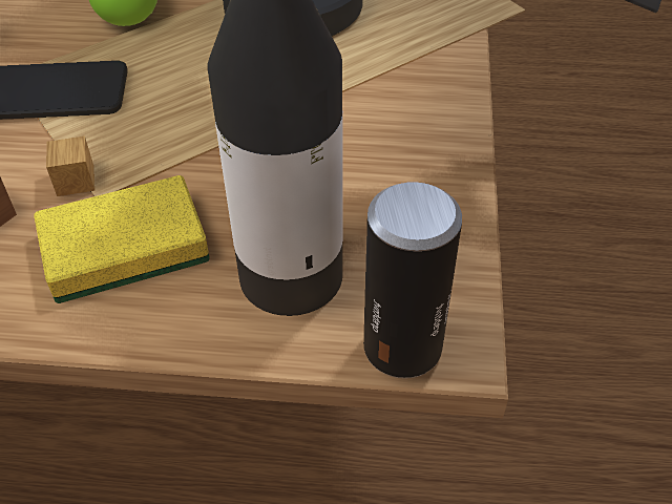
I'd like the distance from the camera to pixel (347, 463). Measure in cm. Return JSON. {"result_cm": 150.2}
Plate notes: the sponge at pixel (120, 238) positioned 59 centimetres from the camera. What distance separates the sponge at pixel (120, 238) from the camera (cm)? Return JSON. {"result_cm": 59}
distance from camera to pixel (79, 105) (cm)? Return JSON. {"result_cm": 71.8}
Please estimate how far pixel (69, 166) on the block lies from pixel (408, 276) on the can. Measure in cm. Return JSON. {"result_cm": 31.5}
